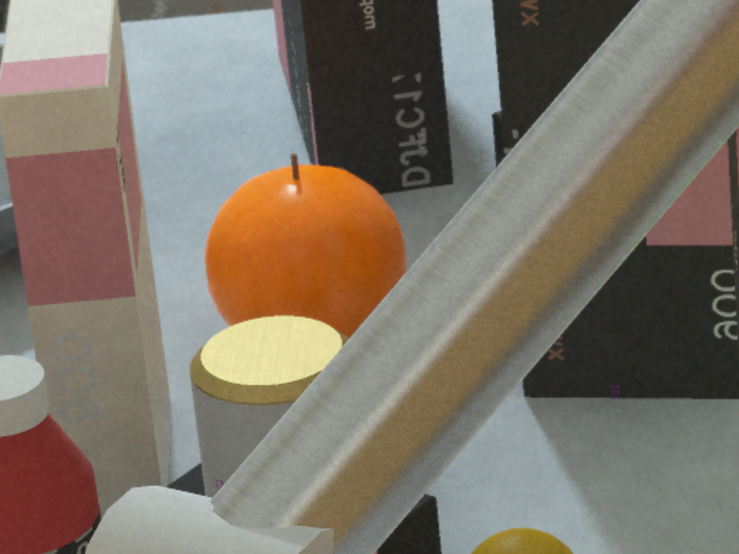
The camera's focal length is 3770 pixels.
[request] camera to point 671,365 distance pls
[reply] 1.405 metres
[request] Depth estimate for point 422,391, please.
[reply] 0.991 metres
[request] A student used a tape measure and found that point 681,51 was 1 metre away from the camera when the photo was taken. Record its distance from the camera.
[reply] 1 metre
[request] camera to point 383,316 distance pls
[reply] 1.003 metres
